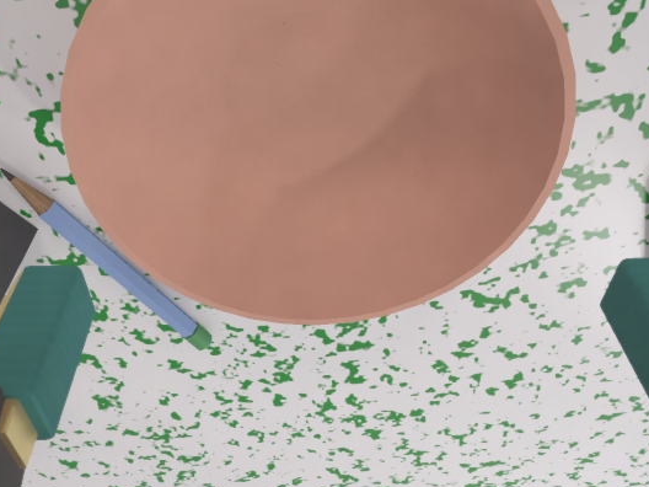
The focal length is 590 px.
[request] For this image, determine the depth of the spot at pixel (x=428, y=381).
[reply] 0.319 m
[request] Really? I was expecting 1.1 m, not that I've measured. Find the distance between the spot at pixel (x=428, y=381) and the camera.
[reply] 0.319 m
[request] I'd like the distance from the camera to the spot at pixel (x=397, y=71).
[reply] 0.195 m
